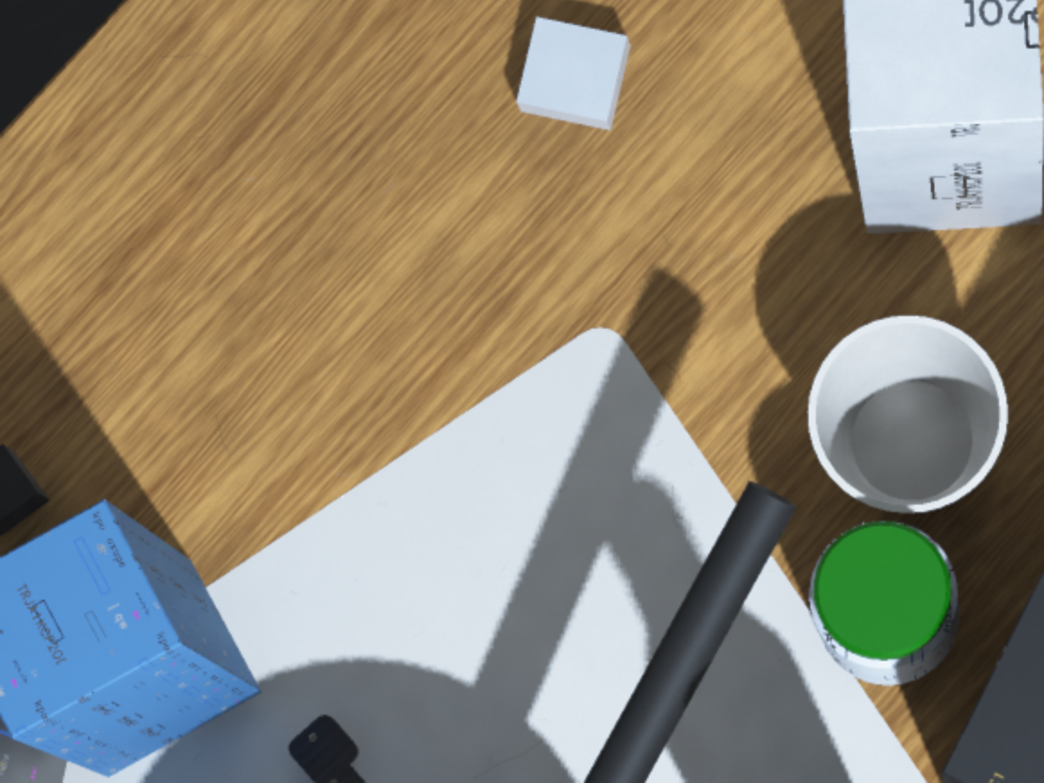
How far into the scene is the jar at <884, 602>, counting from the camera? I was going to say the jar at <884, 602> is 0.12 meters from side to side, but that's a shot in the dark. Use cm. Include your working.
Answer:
True size ≈ 5.9 cm
Opposite edges: (816, 626), (955, 579)
Apparent size = √((955 − 816)² + (626 − 579)²) = 147 px
Focal length ≈ 5000 px
Depth = focal length × true size / apparent size = 5000 × 5.9 / 147 = 200.7 cm
